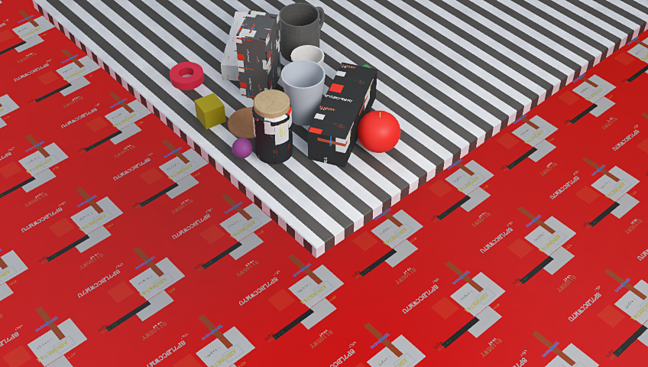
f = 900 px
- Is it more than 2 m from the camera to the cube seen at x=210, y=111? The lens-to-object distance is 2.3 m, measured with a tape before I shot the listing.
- Yes.
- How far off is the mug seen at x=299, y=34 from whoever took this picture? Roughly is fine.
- The distance between the lens and the mug seen at x=299, y=34 is 2.4 m.
